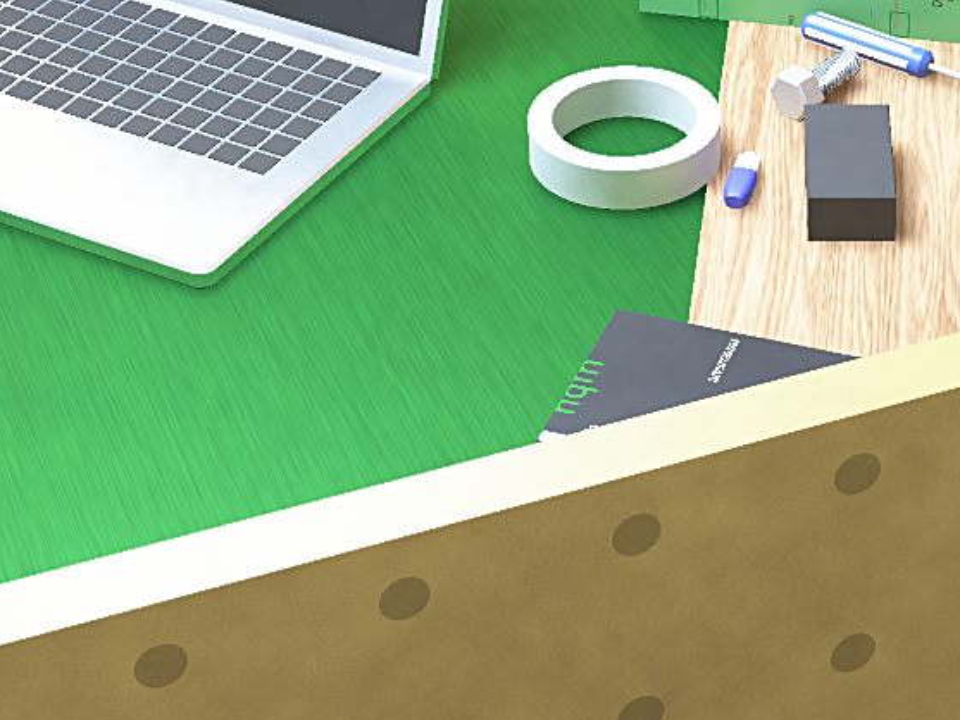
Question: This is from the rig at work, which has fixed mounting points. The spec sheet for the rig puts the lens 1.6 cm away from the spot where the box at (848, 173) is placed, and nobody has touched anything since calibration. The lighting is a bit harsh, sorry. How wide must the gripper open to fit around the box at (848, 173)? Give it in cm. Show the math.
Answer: 1.6 cm can't be right, so I'll go by the picture.
Distance from the camera: about 161.1 cm
Opposite edges: (805, 172), (893, 172)
Size in the image = 893 - 805 = 88 px
Focal length: about 3210 px
Physical size = distance from the camera * size in the image / focal length = 161.1 * 88 / 3210 = 4.4 cm
